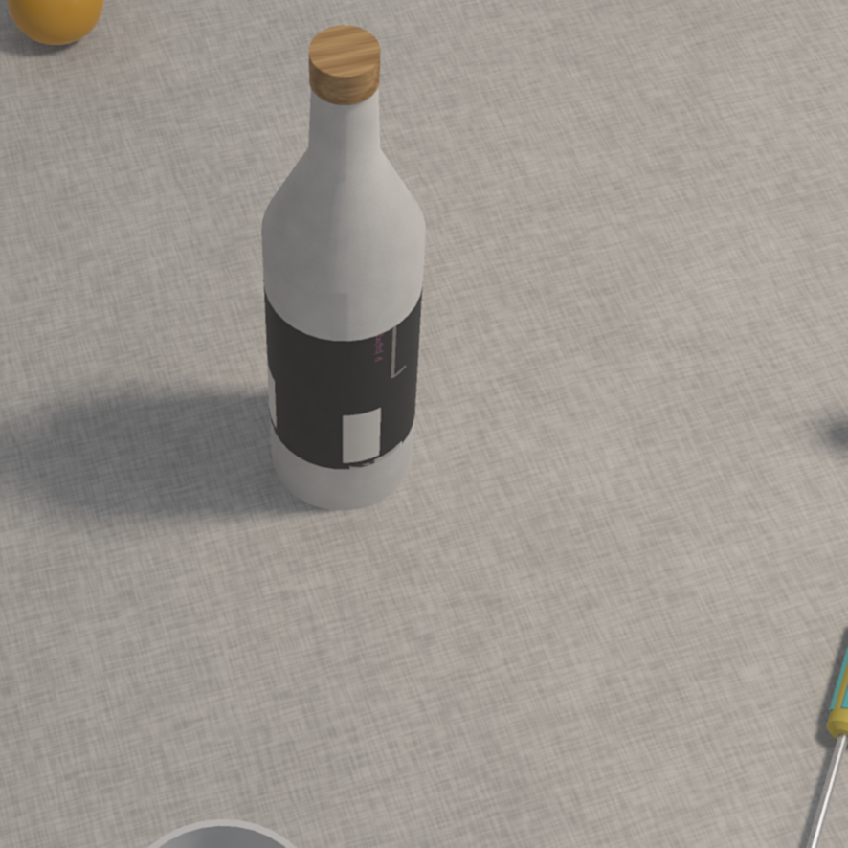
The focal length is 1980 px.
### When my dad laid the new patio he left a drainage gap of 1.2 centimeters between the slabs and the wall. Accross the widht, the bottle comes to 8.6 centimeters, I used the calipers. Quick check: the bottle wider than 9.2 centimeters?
No

